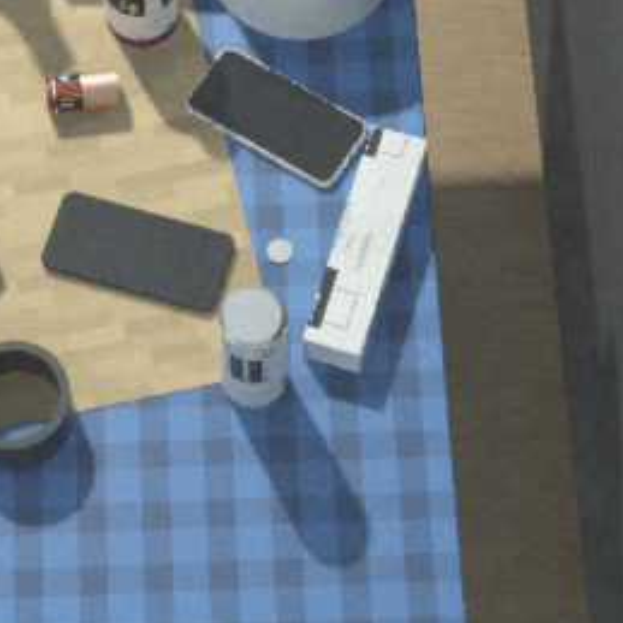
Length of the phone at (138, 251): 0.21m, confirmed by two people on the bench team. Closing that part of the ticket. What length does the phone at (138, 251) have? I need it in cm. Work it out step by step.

Real size: about 21.0 cm (your figure)
Answer: 21.0 cm
